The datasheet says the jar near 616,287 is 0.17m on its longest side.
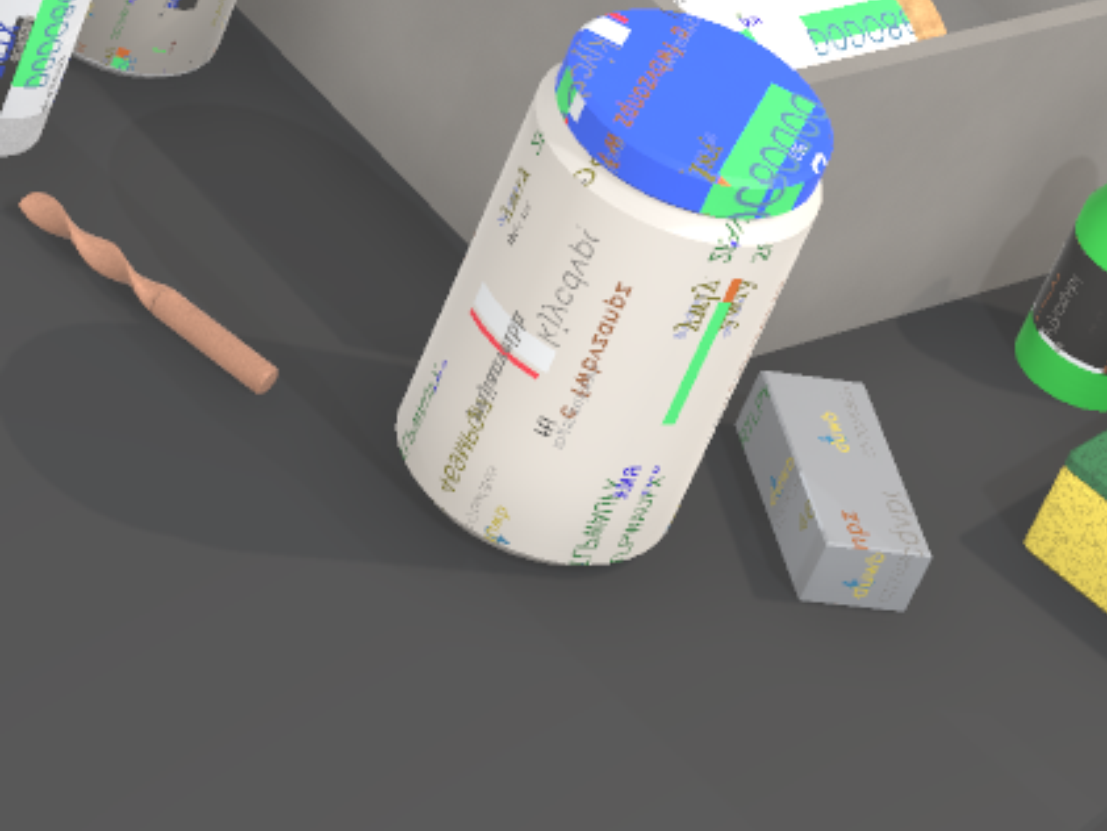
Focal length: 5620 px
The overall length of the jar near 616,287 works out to 0.17m.
